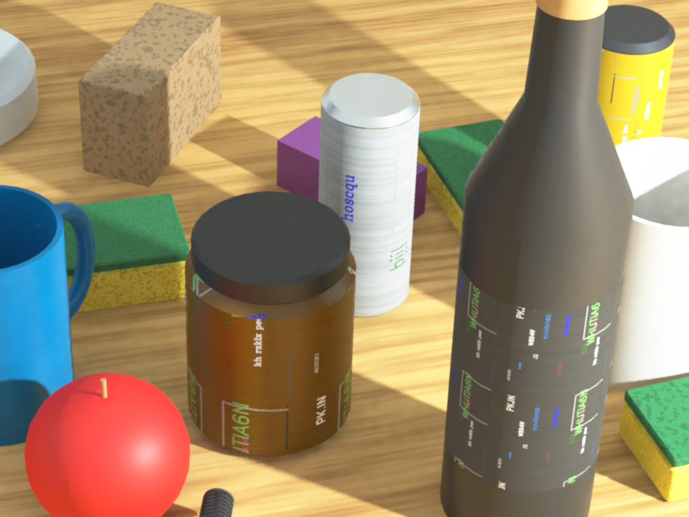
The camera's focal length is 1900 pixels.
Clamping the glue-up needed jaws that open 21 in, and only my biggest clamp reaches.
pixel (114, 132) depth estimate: 46 in
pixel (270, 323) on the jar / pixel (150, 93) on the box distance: 10 in
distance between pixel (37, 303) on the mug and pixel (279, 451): 6 in
